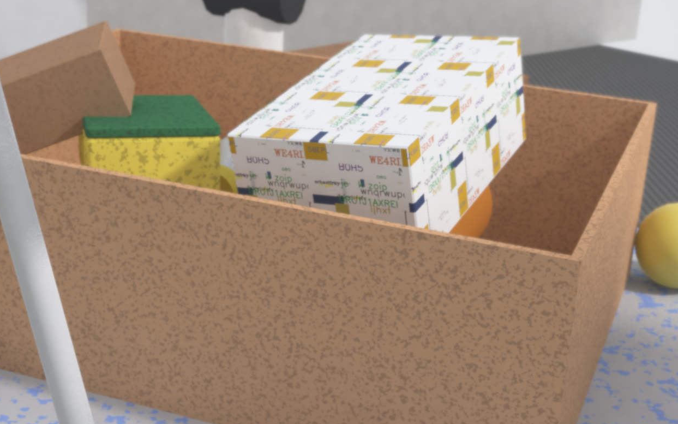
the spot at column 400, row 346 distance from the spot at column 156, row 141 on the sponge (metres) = 0.194
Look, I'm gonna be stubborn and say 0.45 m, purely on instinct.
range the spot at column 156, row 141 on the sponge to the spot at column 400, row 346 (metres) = 0.194
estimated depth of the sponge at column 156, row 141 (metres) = 0.612
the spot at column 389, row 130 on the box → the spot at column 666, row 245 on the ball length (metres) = 0.27
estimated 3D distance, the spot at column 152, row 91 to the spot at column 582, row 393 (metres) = 0.425
